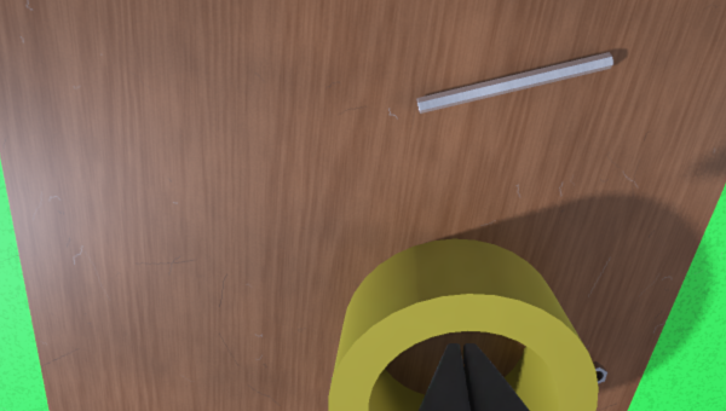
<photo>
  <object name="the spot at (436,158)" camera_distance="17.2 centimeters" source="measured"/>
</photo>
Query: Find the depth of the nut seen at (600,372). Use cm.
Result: The depth is 19.7 centimeters.
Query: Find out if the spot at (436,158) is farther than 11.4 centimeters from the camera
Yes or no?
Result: Yes
